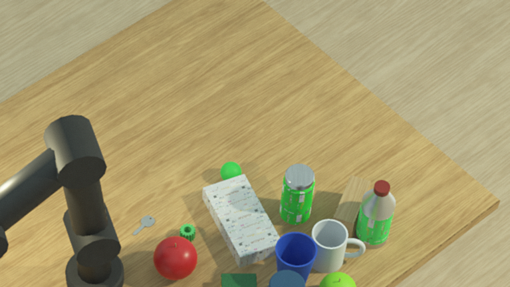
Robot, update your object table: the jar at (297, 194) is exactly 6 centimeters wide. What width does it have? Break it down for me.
Real size = 6.0 cm (your figure)
There's nothing to calculate: the width is 6.0 cm.
